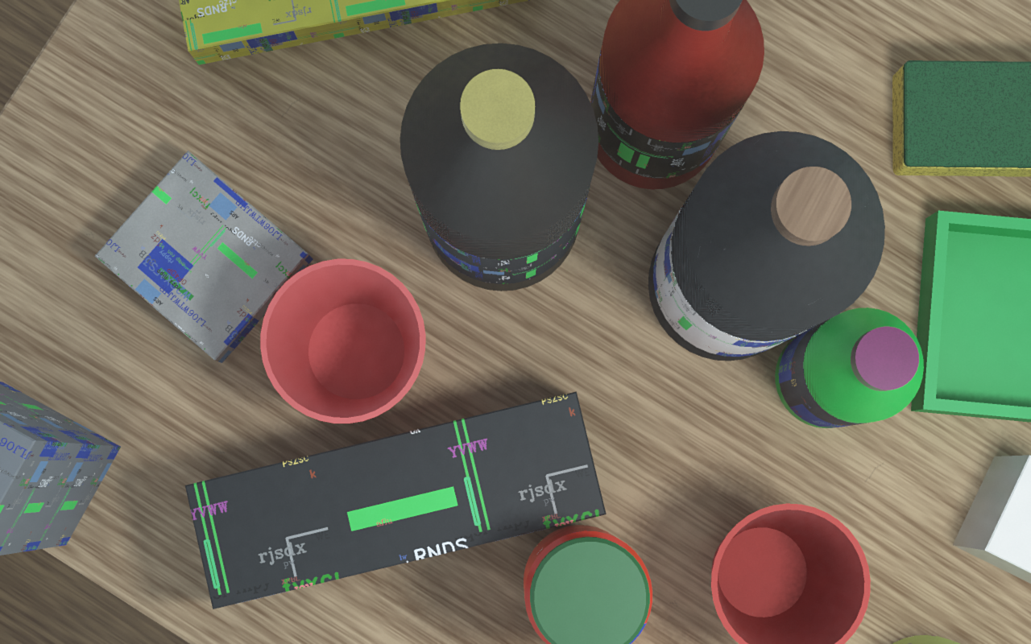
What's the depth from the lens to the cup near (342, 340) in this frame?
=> Approximately 104.8 cm
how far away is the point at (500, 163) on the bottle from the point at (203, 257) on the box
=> Approximately 30.3 cm
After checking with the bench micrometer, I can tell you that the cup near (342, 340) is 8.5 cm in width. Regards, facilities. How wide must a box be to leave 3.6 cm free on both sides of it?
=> 15.7 cm
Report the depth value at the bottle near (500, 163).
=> Approximately 77.6 cm
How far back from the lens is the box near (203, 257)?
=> Approximately 102.8 cm
